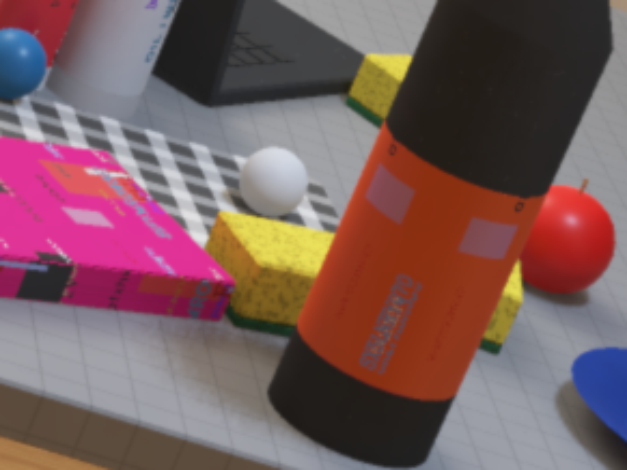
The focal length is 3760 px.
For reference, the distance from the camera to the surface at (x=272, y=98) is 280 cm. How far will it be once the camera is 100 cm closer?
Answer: 180 cm
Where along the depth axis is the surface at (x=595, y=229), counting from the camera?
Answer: around 263 cm
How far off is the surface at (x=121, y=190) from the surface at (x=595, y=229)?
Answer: around 38 cm
